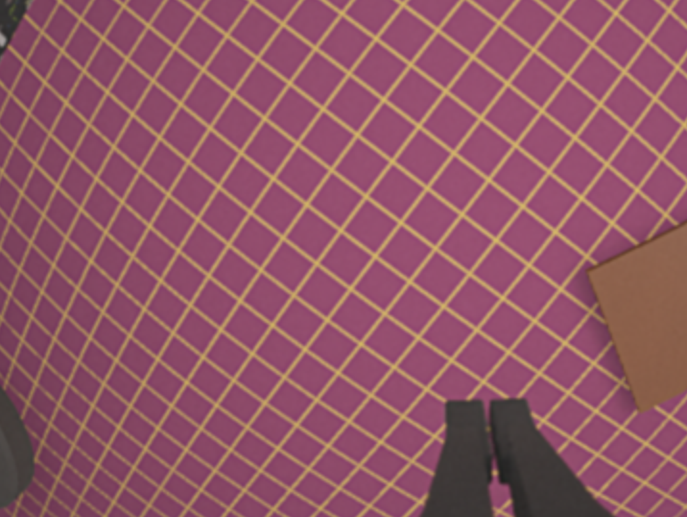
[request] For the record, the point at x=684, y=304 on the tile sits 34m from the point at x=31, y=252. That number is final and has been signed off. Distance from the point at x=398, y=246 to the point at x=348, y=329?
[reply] approximately 0.04m
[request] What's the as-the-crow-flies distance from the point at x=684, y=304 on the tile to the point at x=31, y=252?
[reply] Roughly 0.28m. The 34m figure must have the wrong number or unit.
